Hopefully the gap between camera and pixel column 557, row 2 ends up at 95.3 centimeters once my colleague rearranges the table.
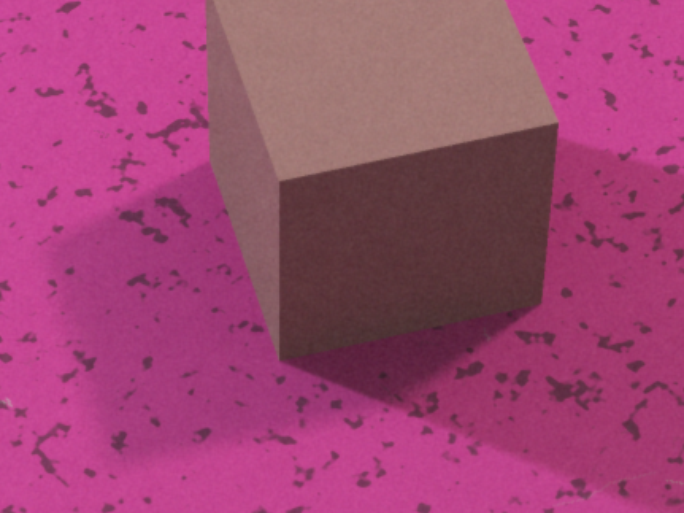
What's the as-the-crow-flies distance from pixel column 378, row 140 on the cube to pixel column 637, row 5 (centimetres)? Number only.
10.2
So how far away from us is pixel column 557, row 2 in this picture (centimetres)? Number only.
62.3
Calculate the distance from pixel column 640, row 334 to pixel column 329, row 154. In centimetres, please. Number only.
7.1
